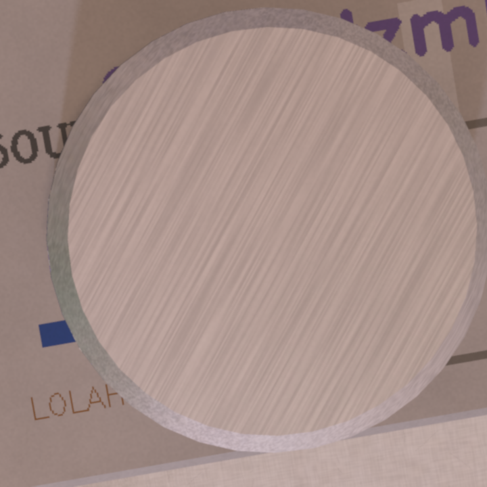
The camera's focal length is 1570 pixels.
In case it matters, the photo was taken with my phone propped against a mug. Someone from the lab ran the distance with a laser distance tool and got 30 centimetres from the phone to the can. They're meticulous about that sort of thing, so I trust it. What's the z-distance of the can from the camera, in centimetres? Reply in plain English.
It's 30 centimetres away.
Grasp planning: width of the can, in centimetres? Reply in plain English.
8.5 centimetres
